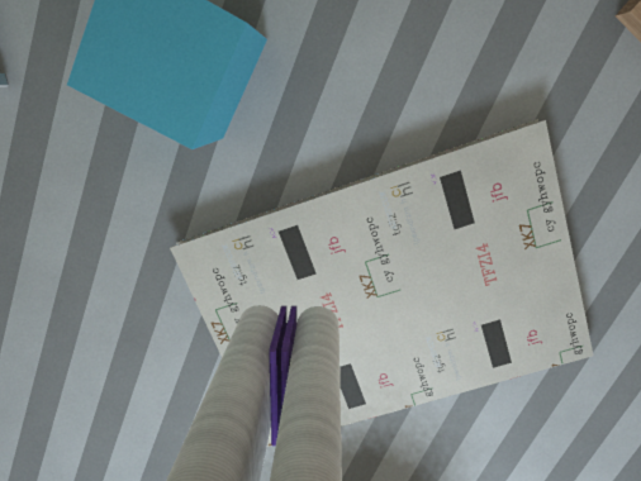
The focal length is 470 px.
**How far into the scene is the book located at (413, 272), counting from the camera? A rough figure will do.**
22 cm.

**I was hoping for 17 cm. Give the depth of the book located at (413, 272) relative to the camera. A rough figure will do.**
22 cm.

